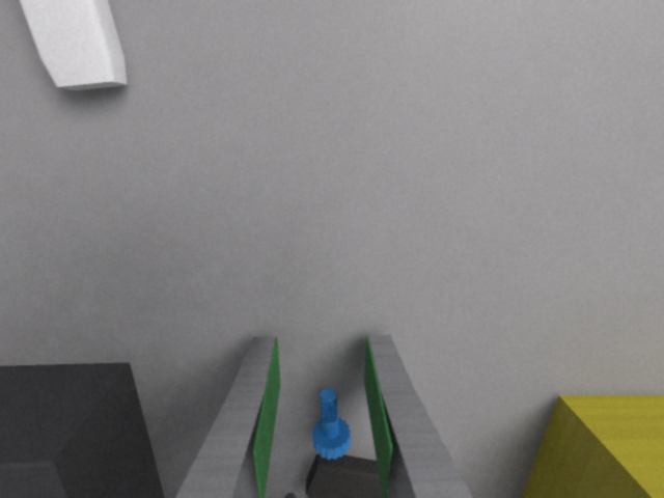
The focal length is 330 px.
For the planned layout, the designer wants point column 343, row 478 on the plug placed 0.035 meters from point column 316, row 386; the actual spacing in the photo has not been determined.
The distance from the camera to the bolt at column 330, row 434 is 0.119 meters.
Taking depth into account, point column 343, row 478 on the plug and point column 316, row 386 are 0.042 meters apart.
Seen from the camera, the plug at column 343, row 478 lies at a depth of 0.131 meters.
